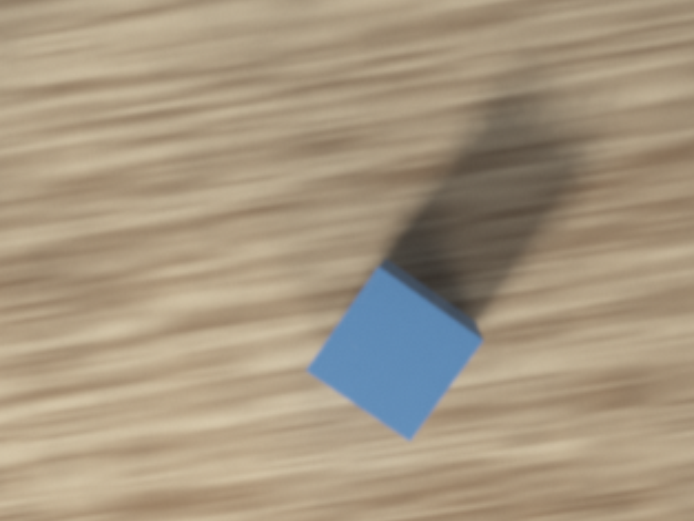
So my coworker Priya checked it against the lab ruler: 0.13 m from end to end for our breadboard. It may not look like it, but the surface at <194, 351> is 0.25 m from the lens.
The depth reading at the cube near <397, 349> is 0.21 m.
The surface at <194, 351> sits 0.25 m from the camera.
